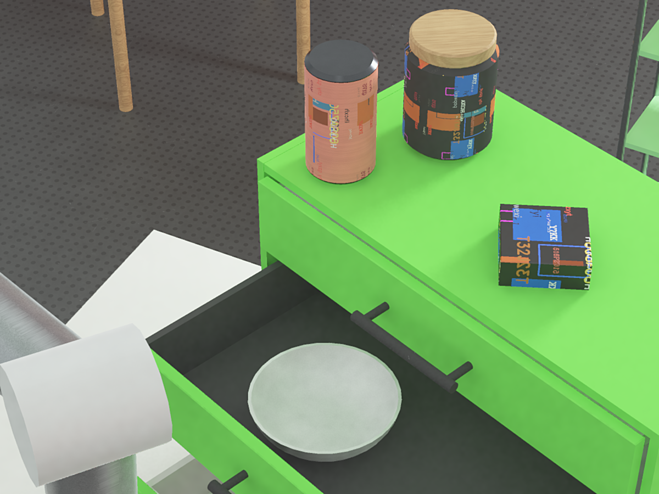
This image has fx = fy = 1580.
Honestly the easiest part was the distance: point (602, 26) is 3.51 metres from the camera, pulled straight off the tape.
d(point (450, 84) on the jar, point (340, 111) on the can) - 0.11 metres.
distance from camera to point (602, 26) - 3.51 metres.
